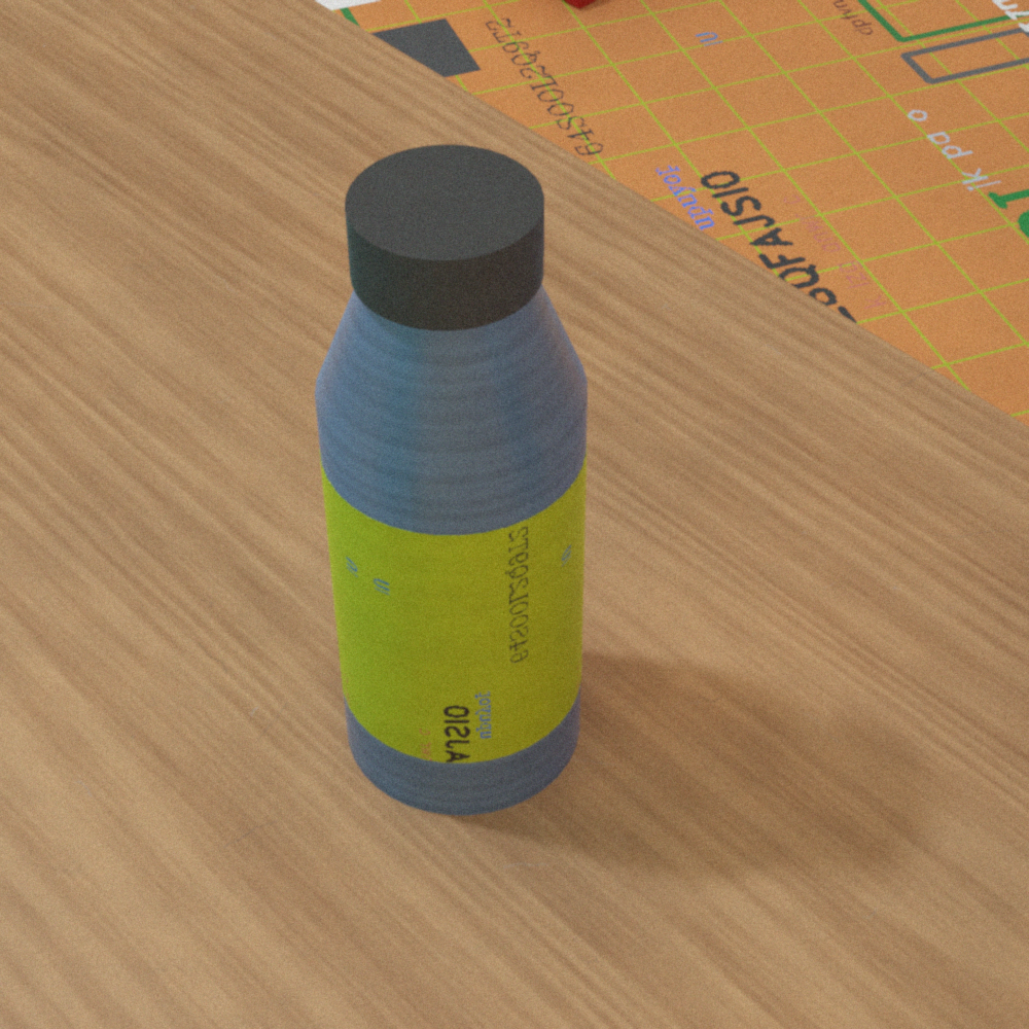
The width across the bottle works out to 4.3 cm.
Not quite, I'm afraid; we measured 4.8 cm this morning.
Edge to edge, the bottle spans 4.8 cm.
